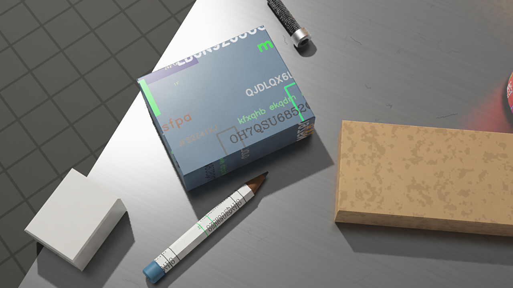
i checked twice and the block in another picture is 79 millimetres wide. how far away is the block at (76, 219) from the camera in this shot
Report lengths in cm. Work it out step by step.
True size ≈ 4.0 cm
Opposite edges: (49, 198), (105, 239)
Size in the image = √((105 − 49)² + (239 − 198)²) = 69 px
Focal length ≈ 730 px
Depth = focal length × true size / size in the image = 730 × 4.0 / 69 = 42.3 cm
